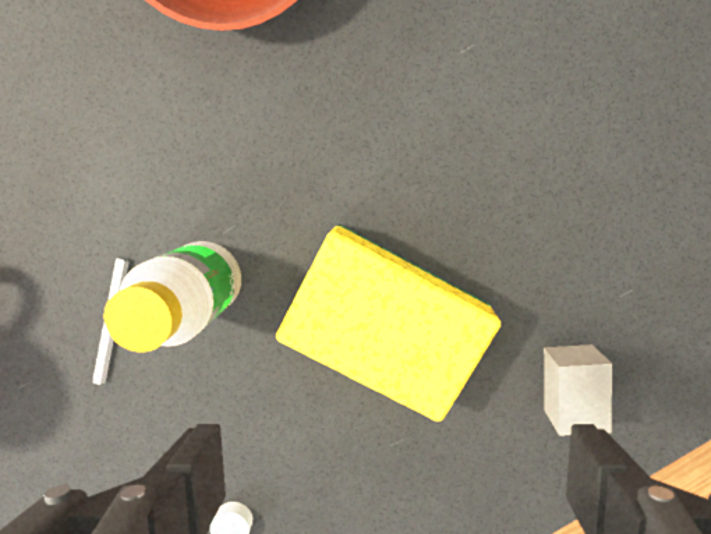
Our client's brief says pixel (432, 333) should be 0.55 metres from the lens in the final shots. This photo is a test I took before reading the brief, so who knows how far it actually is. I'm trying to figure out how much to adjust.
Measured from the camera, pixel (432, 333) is 0.3 metres away.
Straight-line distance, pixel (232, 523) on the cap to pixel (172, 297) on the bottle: 0.18 metres.
